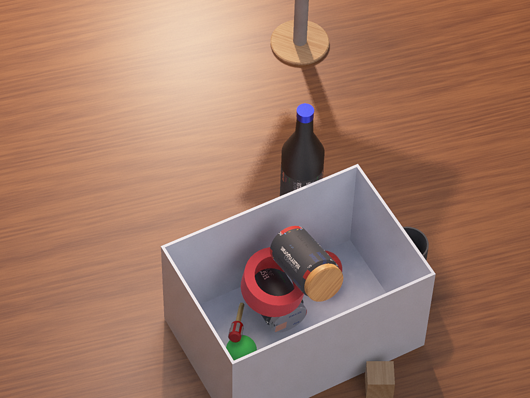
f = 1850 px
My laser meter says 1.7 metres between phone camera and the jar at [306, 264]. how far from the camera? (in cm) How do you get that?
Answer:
Depth ≈ 170.0 cm (as stated)
There's nothing to calculate: the depth is 170.0 cm.
